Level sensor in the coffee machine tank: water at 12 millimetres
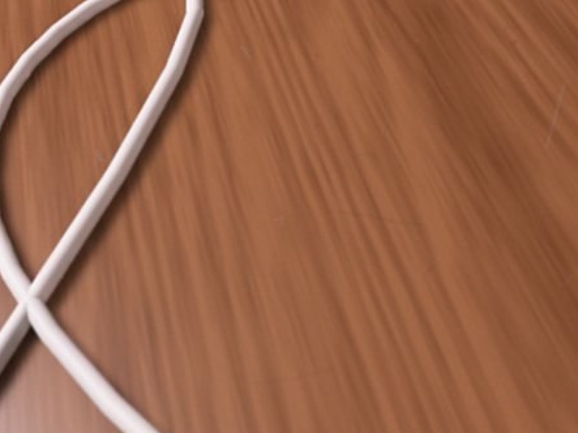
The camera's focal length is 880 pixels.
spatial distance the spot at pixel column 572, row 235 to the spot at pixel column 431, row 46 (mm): 65
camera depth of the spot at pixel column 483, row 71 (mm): 207
